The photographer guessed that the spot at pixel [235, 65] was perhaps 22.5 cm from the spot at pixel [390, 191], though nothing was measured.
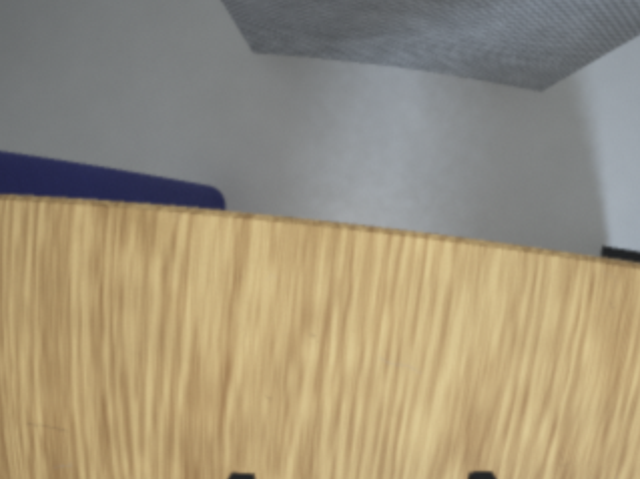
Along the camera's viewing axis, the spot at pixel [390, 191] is 108.8 cm out.
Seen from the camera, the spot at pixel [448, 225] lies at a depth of 108.5 cm.
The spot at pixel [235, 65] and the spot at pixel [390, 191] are 42.1 cm apart.
